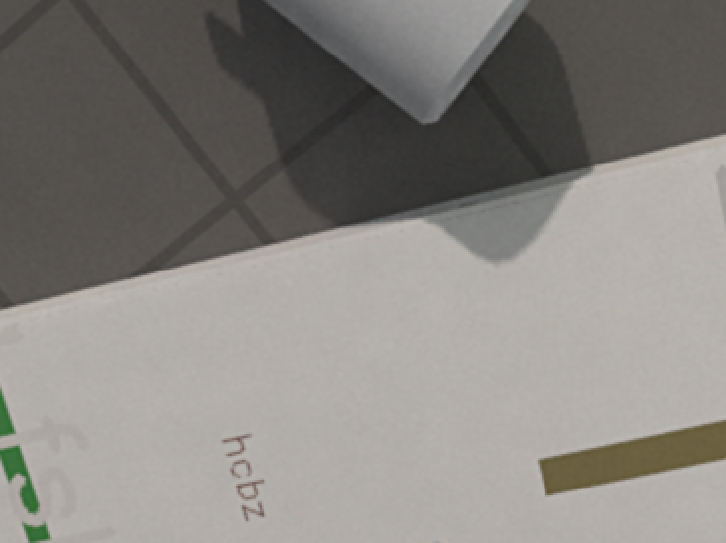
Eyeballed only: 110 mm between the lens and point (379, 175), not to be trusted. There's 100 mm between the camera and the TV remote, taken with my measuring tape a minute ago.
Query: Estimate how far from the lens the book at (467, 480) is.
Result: 151 mm
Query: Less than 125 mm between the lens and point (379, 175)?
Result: no
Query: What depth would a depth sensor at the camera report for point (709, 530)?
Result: 148 mm
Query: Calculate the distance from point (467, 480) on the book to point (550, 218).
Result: 41 mm
